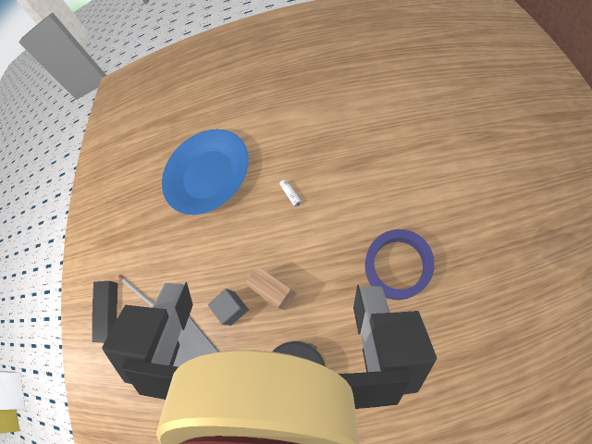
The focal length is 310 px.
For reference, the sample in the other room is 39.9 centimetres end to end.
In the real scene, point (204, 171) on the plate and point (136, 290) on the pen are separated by 25.8 centimetres, point to point.
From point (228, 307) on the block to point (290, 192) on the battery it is 20.6 centimetres.
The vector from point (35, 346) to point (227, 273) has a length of 166.8 centimetres.
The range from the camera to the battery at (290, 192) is 49.8 centimetres.
